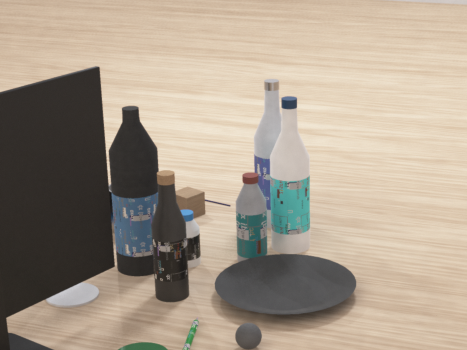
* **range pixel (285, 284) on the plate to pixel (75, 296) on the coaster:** 0.38 meters
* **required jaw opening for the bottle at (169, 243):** 0.06 meters
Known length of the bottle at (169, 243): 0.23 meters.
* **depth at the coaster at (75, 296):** 1.86 meters
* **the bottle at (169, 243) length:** 0.23 meters
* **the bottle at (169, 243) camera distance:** 1.8 meters
